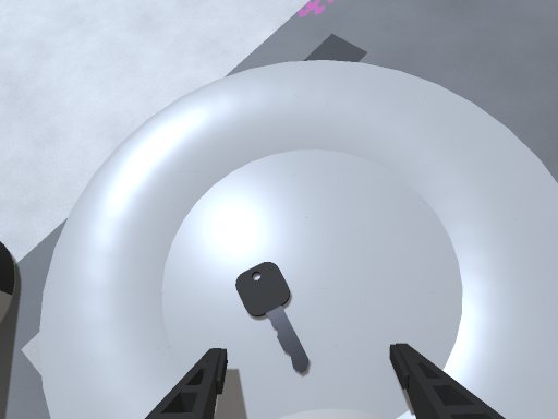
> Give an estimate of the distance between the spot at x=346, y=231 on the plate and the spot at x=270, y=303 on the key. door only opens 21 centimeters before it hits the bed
4.7 centimeters.
